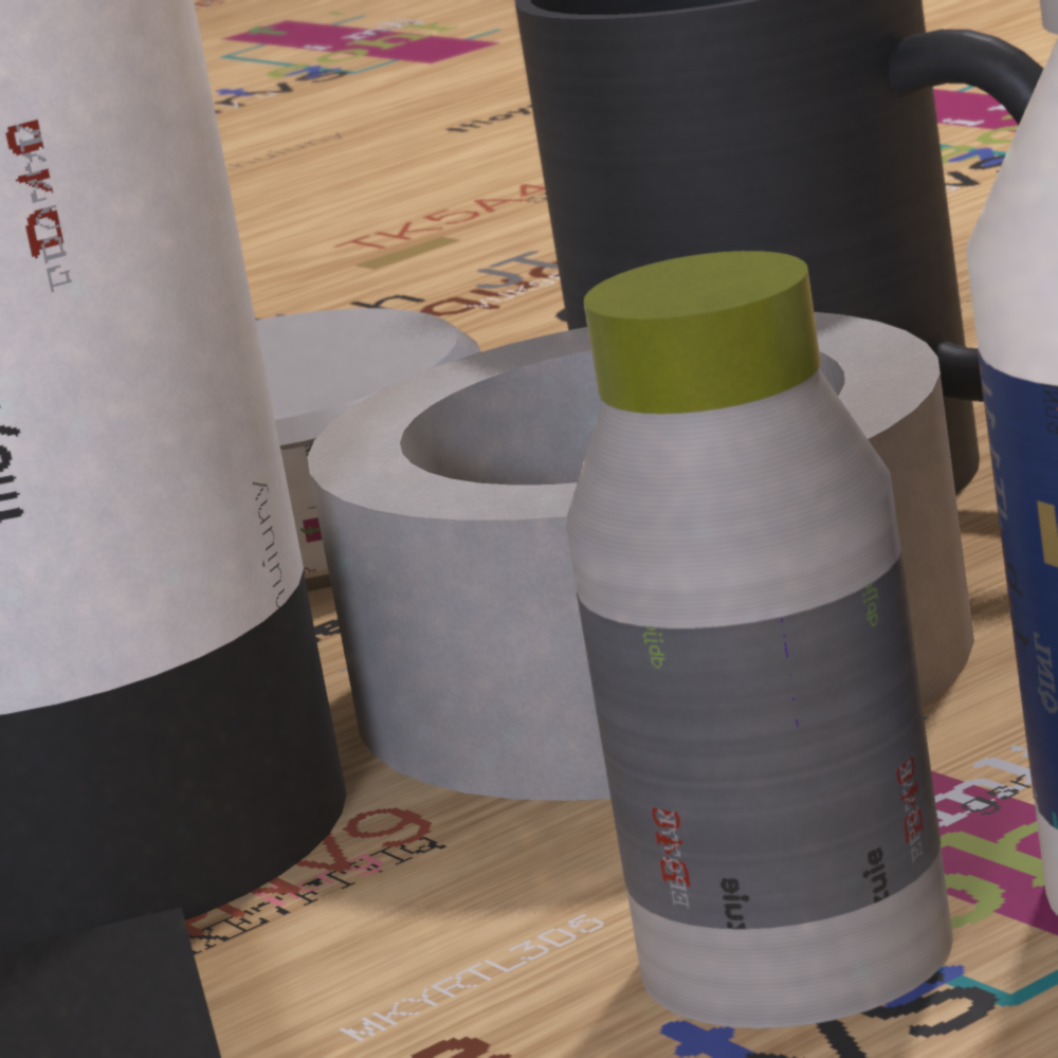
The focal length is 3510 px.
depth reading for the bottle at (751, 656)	46 centimeters
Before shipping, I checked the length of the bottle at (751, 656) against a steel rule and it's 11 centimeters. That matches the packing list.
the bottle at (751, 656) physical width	5 centimeters
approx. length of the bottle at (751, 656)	11 centimeters
